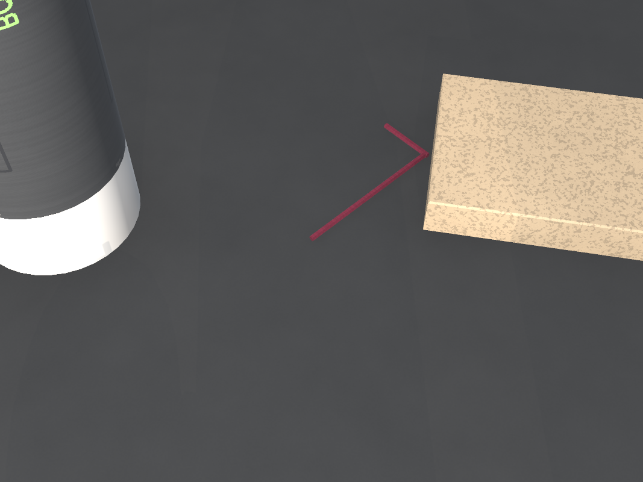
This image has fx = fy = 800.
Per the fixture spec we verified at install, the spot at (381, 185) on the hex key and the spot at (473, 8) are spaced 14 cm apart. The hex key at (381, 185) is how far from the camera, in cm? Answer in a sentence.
That's 34.6 cm.
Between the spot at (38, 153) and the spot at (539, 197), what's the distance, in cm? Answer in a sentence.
I get 19.1 cm.
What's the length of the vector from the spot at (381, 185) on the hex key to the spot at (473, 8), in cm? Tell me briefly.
Straight line: 14 cm.
